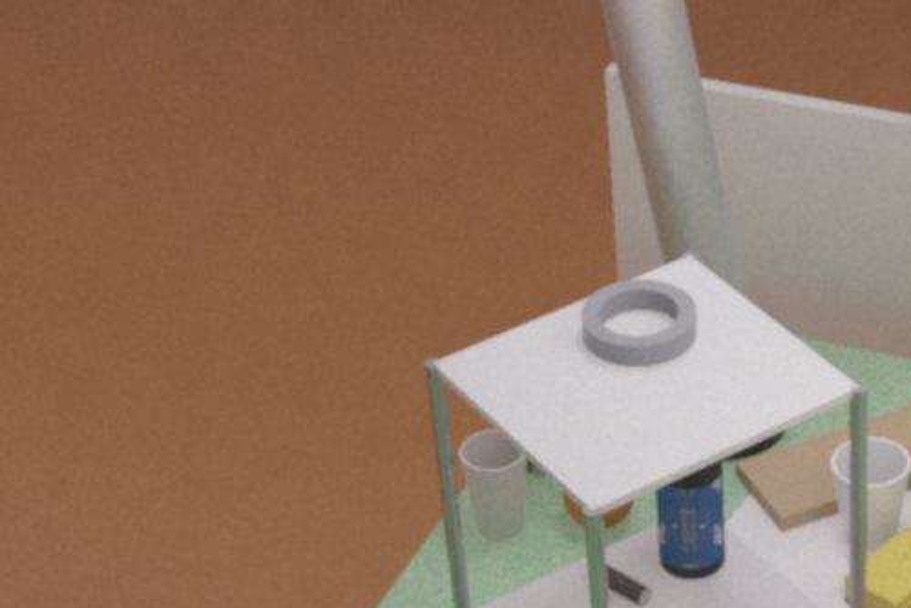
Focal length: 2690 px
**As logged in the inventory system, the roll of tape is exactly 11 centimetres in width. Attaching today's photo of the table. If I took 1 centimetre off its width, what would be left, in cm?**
10 centimetres

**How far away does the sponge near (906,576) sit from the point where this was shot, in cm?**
280 centimetres

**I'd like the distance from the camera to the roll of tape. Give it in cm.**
258 centimetres

